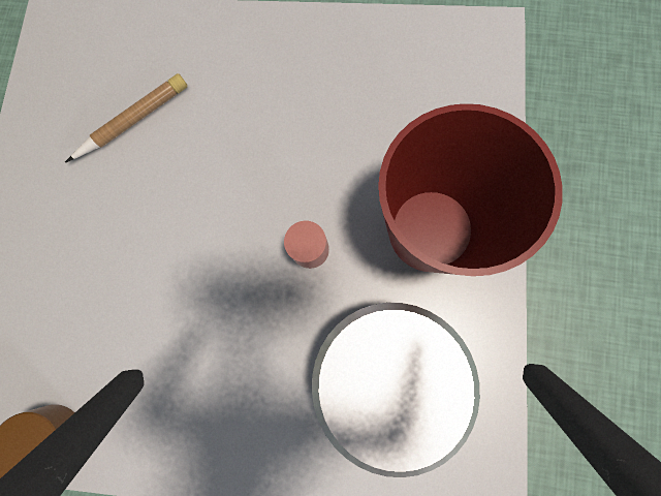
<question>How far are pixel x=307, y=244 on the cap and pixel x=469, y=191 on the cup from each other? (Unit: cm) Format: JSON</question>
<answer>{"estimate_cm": 9.8}</answer>
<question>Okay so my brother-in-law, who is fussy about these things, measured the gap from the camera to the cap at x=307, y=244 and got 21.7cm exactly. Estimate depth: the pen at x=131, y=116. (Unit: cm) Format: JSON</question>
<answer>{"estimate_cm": 25.9}</answer>
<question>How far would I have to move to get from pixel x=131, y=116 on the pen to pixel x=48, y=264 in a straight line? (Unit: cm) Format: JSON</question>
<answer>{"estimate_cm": 11.1}</answer>
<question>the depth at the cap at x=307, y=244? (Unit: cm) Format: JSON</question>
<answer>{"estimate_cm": 21.7}</answer>
